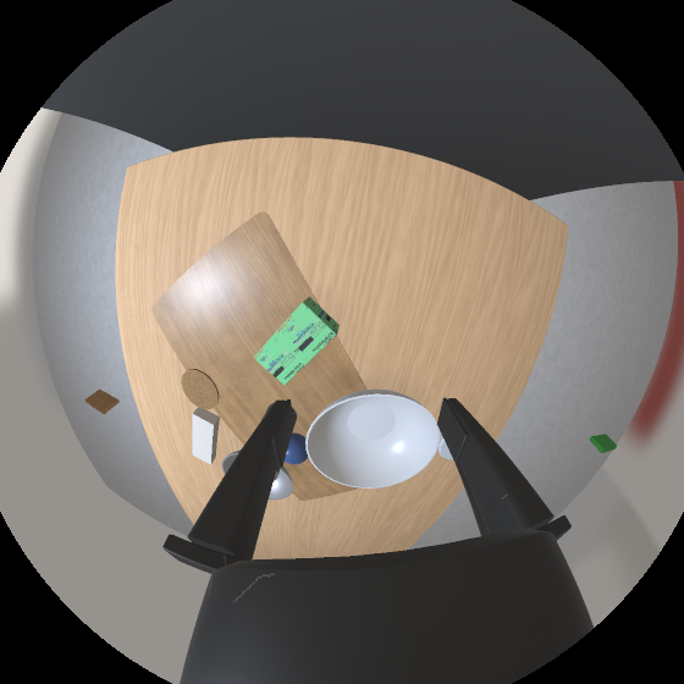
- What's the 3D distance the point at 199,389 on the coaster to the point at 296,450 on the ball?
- 8 inches.
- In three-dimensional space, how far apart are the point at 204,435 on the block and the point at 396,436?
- 14 inches.
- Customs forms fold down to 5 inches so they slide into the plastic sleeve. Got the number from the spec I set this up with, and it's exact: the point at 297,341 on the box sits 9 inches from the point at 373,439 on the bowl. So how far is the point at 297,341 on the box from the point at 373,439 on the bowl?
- 9 inches.
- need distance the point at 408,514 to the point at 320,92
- 35 inches.
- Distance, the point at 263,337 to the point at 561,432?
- 102 inches.
